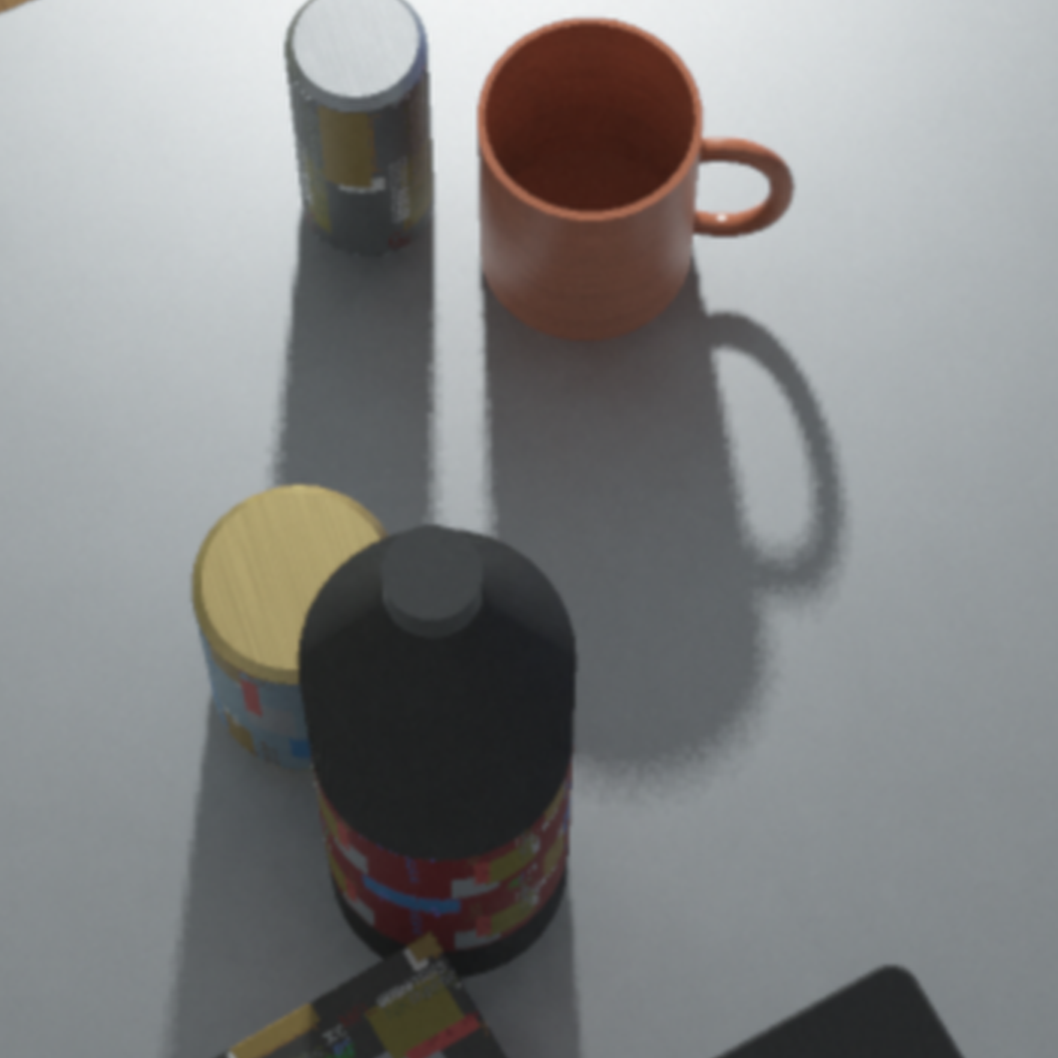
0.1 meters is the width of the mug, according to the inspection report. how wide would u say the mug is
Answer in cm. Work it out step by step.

Physical span = 10.0 cm (as stated)
So the width is 10.0 cm.
